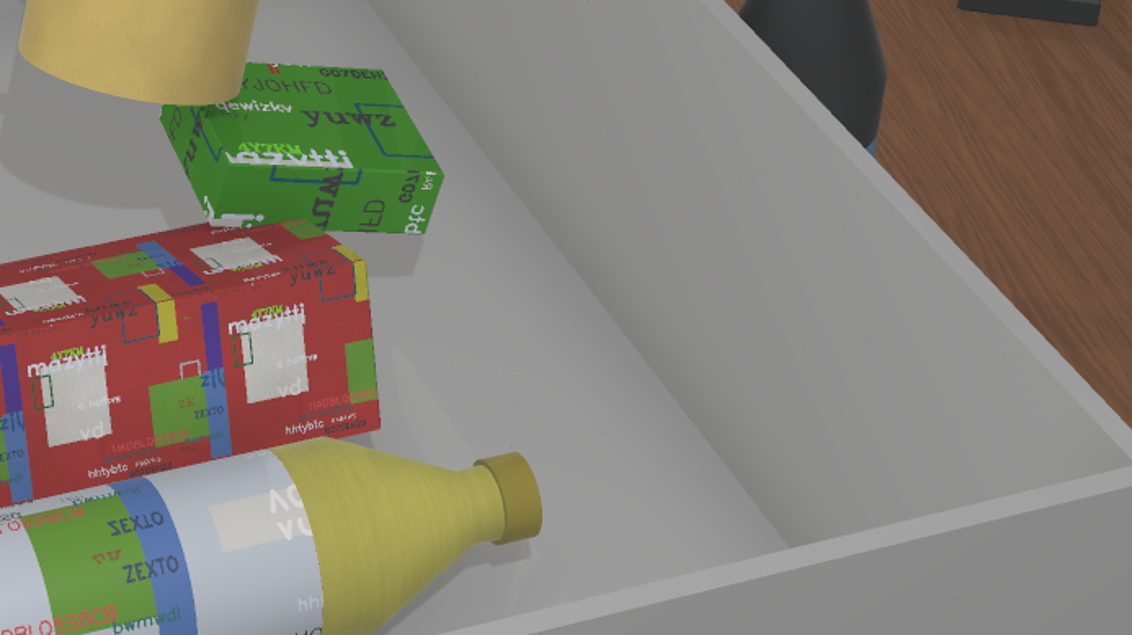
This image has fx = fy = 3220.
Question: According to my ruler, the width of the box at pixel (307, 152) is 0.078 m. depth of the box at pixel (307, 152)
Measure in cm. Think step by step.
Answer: True span = 7.8 cm (given)
Endpoints: (171, 141), (430, 152)
Span in the image = √((430 − 171)² + (152 − 141)²) = 259 px
Distance = focal length × true span ÷ span in the image = 3220 × 7.8 ÷ 259 = 97.0 cm
